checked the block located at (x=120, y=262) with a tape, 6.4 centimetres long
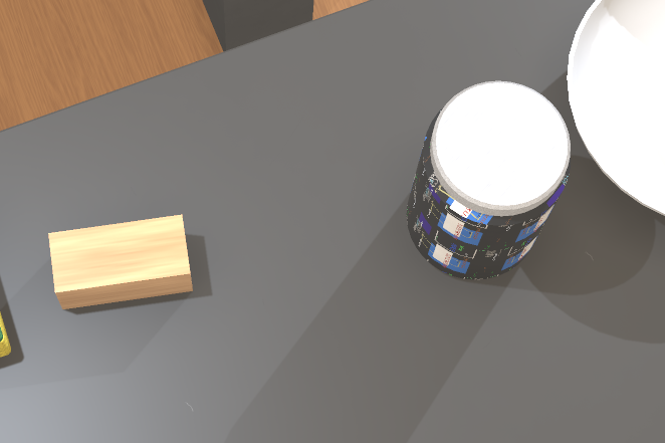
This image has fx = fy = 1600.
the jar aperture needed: 6.3 centimetres
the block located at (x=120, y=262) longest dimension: 6.4 centimetres
